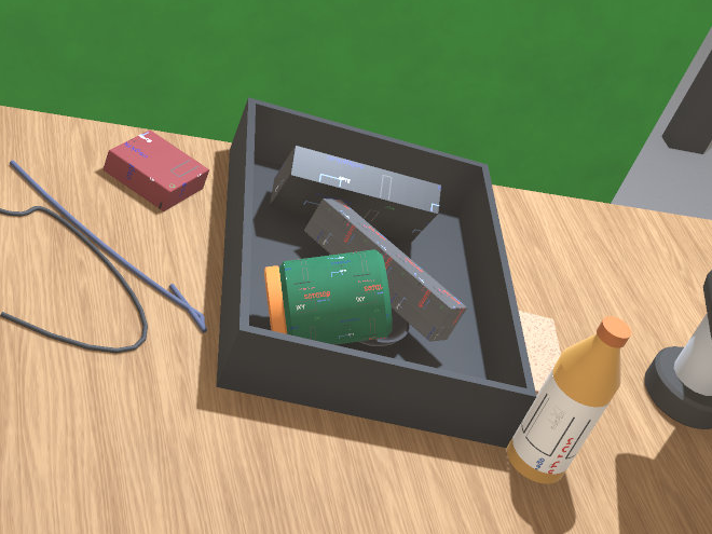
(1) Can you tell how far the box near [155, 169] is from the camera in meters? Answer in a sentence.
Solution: Relative to the camera, the box near [155, 169] sits at a depth of 1.4 m.
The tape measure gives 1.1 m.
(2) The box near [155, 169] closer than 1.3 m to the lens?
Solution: yes
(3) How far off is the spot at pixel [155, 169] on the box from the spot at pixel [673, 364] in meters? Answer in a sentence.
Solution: Taking depth into account, the spot at pixel [155, 169] on the box and the spot at pixel [673, 364] are 0.5 m apart.
